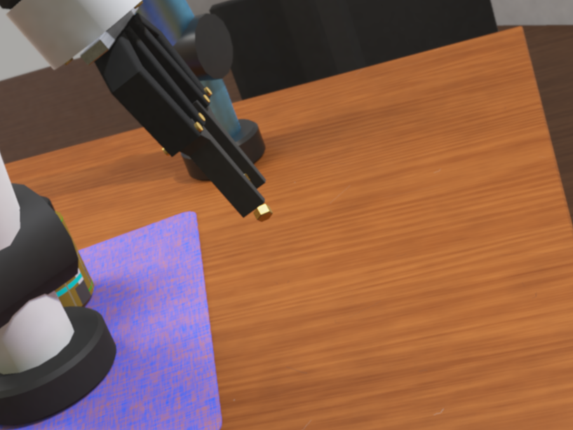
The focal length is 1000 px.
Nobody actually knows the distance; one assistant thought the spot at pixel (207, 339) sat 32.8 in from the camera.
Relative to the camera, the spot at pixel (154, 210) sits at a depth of 44.3 in.
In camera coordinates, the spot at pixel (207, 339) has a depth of 33 in.
